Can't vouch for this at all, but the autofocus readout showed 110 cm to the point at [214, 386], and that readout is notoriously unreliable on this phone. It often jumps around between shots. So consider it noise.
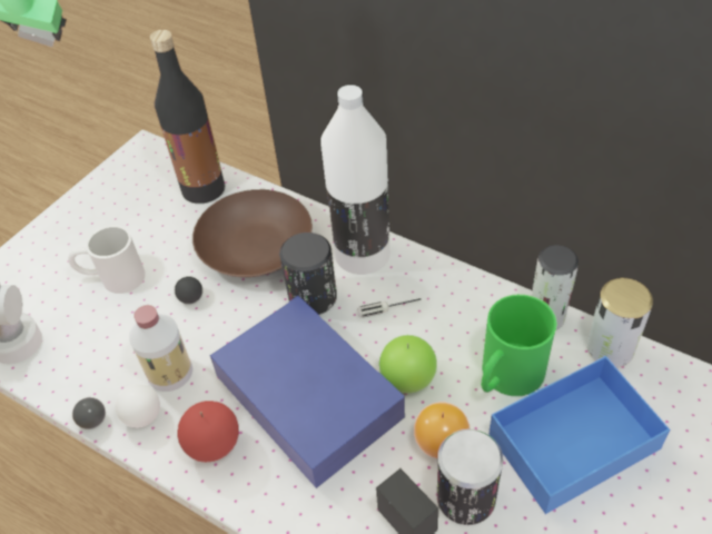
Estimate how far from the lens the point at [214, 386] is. 111.5 cm
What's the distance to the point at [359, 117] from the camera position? 103.9 cm
